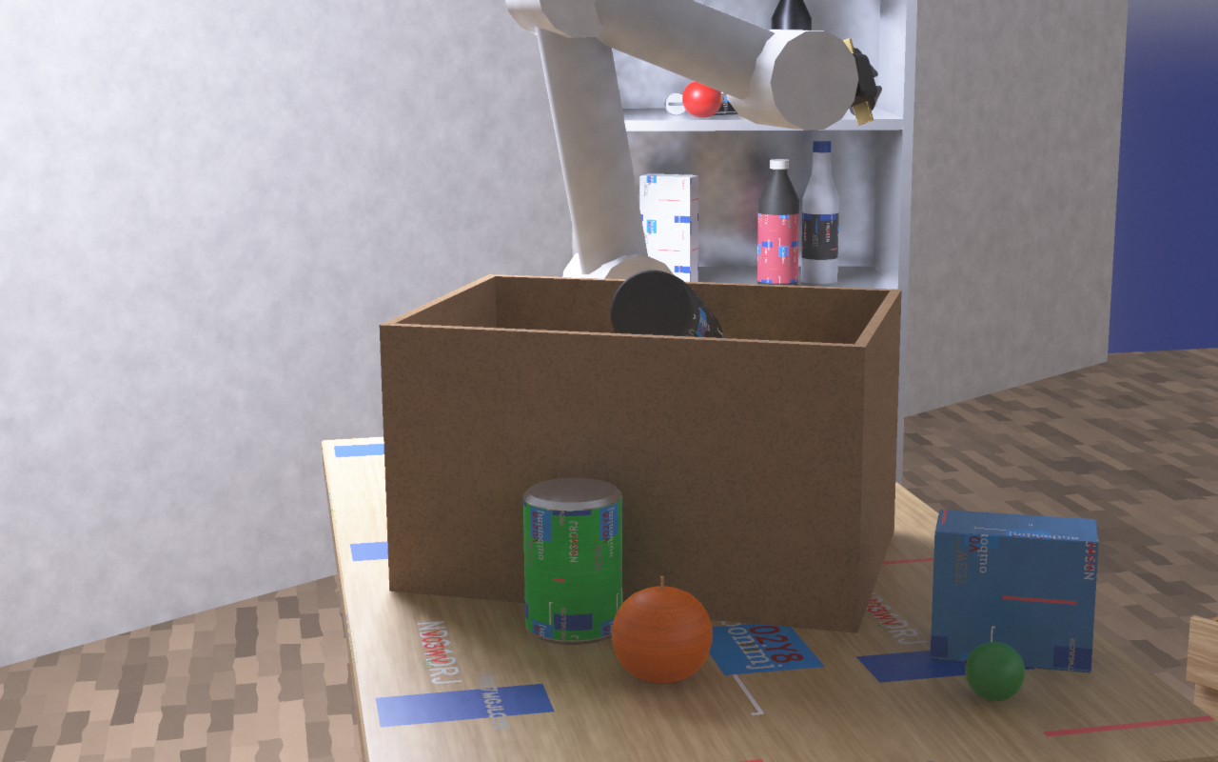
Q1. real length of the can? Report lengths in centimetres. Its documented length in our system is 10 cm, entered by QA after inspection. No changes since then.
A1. 10 cm.

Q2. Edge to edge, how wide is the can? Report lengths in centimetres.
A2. 6 cm

